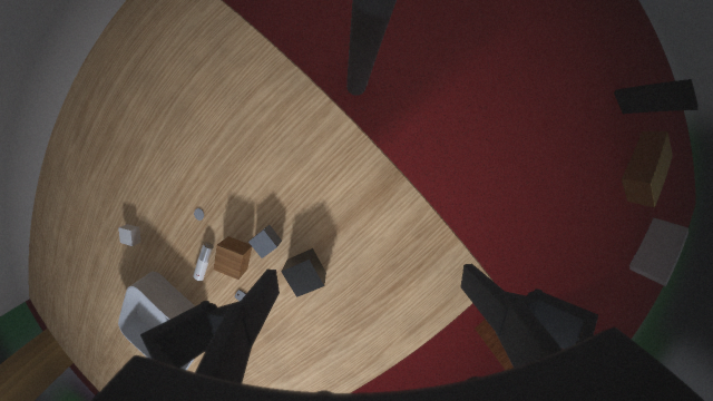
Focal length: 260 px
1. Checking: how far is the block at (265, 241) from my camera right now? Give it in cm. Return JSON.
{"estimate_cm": 32.3}
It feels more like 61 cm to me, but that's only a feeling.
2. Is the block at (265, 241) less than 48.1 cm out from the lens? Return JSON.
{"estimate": true}
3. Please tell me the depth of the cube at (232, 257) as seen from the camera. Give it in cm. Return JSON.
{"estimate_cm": 31.3}
